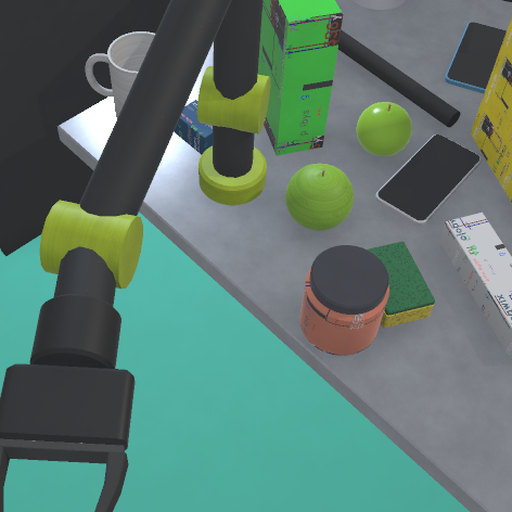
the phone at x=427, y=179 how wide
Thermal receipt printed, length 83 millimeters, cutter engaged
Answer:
approx. 71 millimeters
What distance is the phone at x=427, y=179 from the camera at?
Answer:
approx. 1001 millimeters
